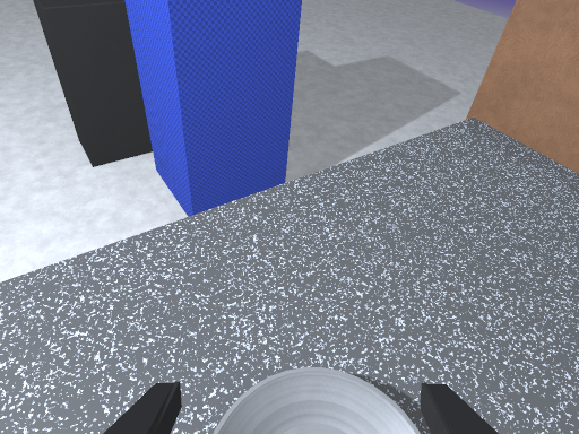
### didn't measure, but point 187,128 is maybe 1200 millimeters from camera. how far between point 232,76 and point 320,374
1114 millimeters

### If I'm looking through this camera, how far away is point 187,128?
1254 millimeters

